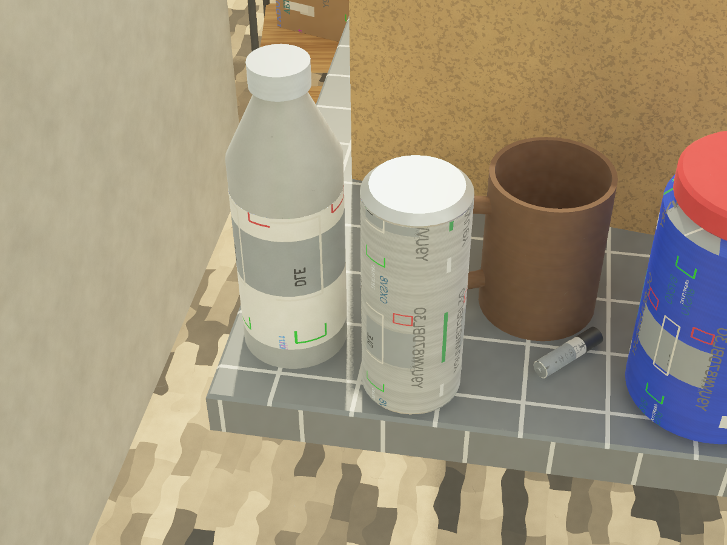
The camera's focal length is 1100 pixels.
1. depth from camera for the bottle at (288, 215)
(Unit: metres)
0.533
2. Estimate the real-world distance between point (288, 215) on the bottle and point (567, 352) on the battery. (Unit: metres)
0.177
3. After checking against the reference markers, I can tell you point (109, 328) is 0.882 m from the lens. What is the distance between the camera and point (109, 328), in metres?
0.882
